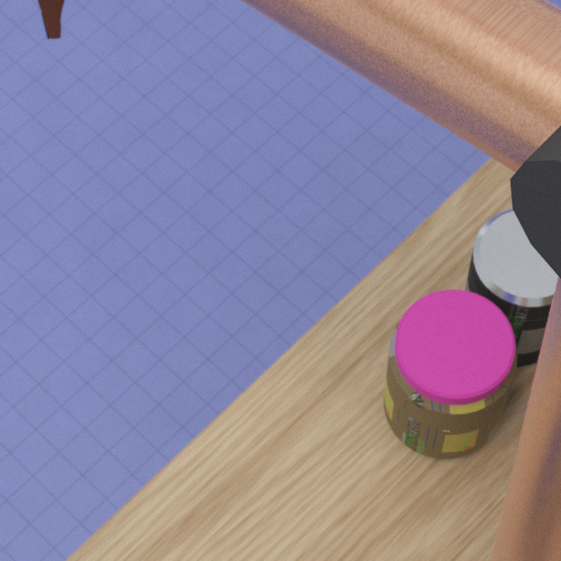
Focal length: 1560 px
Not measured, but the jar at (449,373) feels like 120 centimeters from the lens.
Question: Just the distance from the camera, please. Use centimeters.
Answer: 99.1 centimeters

